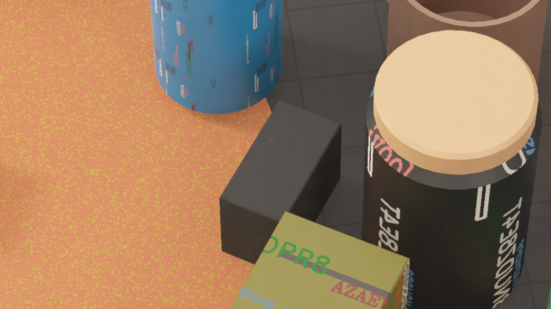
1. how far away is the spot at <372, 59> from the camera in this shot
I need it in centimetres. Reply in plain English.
The distance from the camera to the spot at <372, 59> is 126.9 cm.
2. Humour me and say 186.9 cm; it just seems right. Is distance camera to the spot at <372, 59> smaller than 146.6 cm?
Yes.
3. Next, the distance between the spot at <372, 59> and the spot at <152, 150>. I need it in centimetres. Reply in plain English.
Measured in 3D, the distance from the spot at <372, 59> to the spot at <152, 150> is 12.7 cm.
